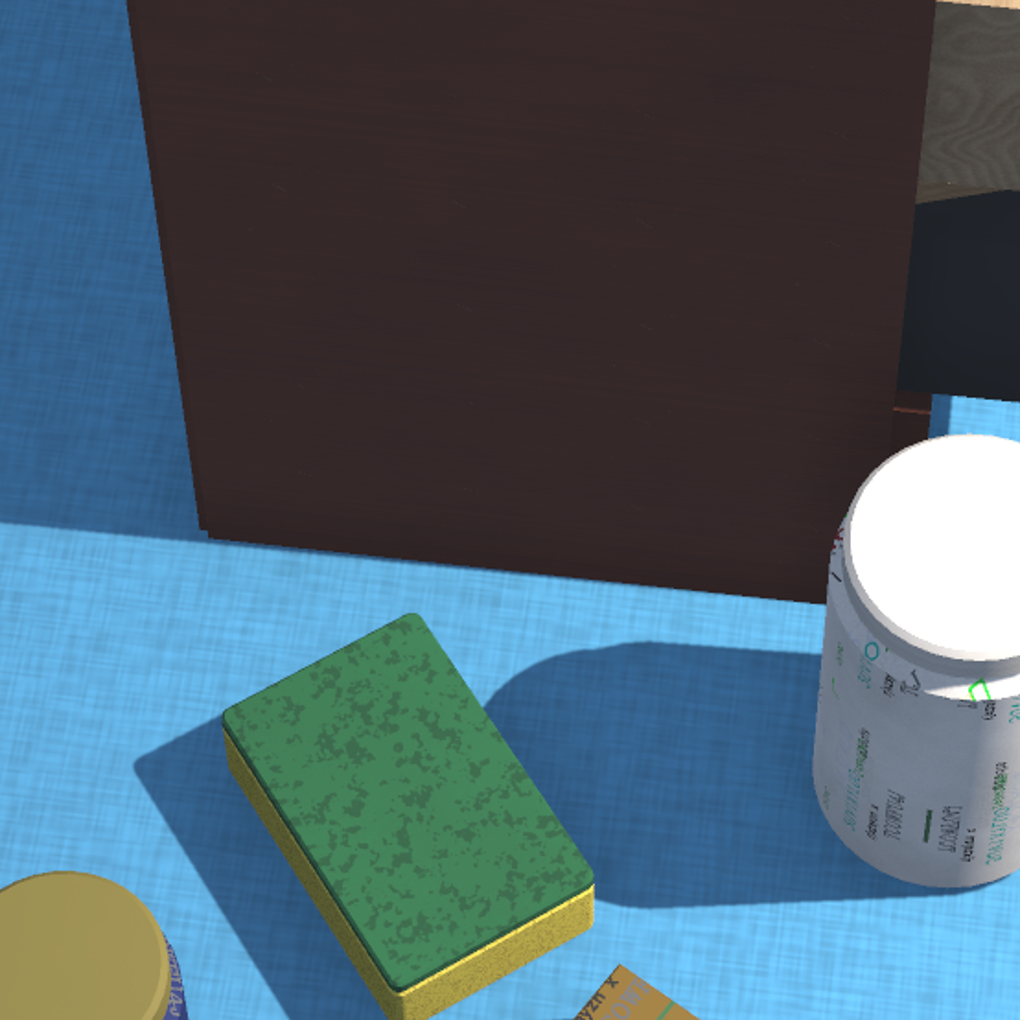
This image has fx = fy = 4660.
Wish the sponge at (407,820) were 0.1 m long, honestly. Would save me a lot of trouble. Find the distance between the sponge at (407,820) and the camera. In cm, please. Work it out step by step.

True size ≈ 11.7 cm
Endpoints: (311, 663), (508, 973)
Size in the image = √((508 - 311)² + (973 - 663)²) = 367 px
Depth = focal length · true size / size in the image = 4660 · 11.7 / 367 = 148.6 cm
